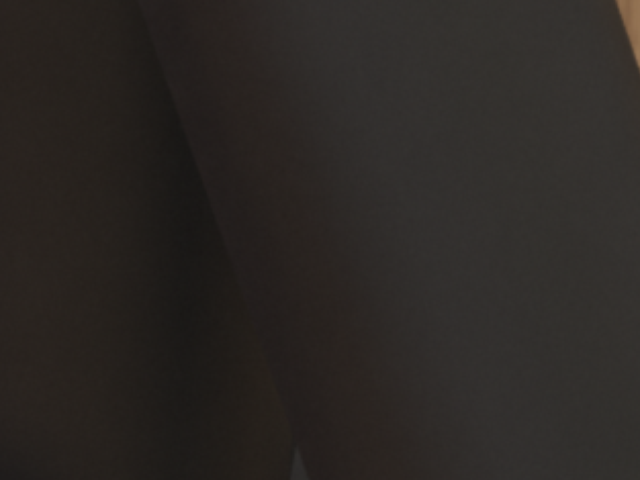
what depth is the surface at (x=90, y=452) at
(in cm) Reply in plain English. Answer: Along the camera's viewing axis, the surface at (x=90, y=452) is 90.5 centimetres out.
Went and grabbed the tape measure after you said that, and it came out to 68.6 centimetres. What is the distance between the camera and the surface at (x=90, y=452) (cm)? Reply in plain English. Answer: The camera is separated from the surface at (x=90, y=452) by 68.6 centimetres.
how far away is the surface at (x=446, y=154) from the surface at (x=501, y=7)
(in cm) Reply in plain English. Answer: The straight-line distance between the surface at (x=501, y=7) and the surface at (x=446, y=154) is 2.1 centimetres.
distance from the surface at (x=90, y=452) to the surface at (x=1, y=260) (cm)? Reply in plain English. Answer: Straight-line distance, the surface at (x=90, y=452) to the surface at (x=1, y=260): 3.4 centimetres.
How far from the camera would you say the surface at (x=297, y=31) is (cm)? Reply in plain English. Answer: The z-distance from the camera to the surface at (x=297, y=31) is 60.4 centimetres.
